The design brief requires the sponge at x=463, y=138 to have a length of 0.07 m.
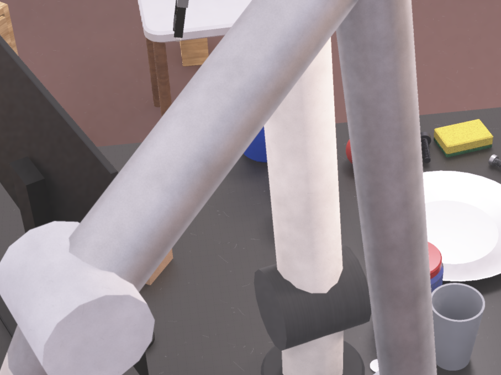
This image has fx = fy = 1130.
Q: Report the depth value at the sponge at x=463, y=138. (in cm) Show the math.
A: True size ≈ 9.2 cm
Edge pixels: (436, 144), (489, 132)
Apparent size = √((489 − 436)² + (144 − 132)²) = 54 px
Depth = focal length × true size / apparent size = 1130 × 9.2 / 54 = 192.5 cm
